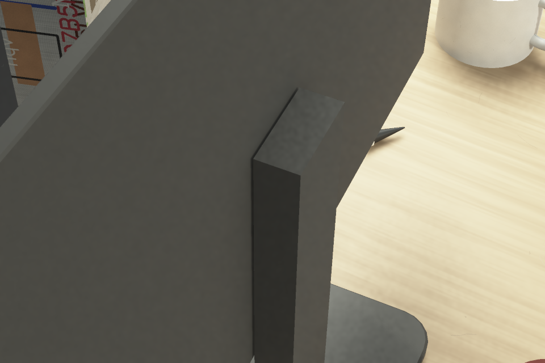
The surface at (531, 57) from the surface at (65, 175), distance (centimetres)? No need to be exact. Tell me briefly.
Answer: 72 centimetres or so.
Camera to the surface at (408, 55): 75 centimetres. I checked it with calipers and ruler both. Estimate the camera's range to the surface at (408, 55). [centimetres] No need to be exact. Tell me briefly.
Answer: It's 75 centimetres, as stated.
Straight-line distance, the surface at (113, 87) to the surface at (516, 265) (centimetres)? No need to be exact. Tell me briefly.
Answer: I get 50 centimetres.
